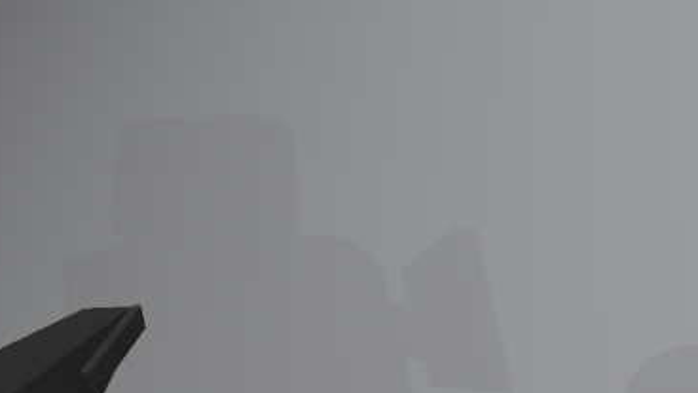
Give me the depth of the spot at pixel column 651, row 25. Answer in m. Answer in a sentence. Relative to the camera, the spot at pixel column 651, row 25 sits at a depth of 0.31 meters.
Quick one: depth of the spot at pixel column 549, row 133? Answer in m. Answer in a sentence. The depth of the spot at pixel column 549, row 133 is 0.31 meters.
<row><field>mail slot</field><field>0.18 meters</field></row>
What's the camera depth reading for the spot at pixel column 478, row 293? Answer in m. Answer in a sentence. The camera sees the spot at pixel column 478, row 293 at a depth of 0.28 meters.
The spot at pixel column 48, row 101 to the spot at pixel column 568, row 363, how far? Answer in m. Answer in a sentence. Taking depth into account, the spot at pixel column 48, row 101 and the spot at pixel column 568, row 363 are 0.48 meters apart.
